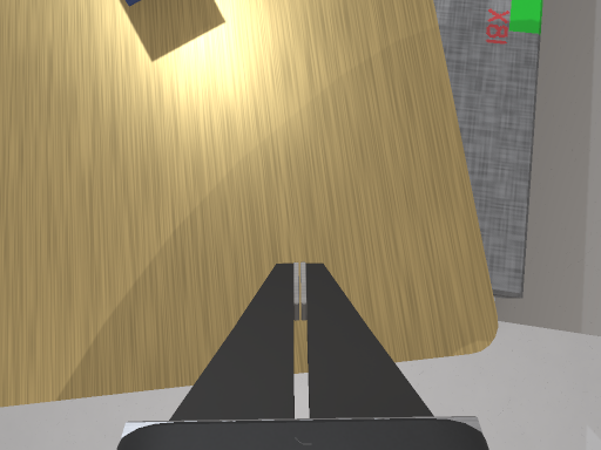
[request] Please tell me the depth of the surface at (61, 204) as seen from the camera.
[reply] 21.2 centimeters
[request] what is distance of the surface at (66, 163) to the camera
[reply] 21.6 centimeters
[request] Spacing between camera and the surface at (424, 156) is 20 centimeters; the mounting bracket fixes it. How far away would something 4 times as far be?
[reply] 80 centimeters
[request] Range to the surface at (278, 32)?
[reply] 21.7 centimeters
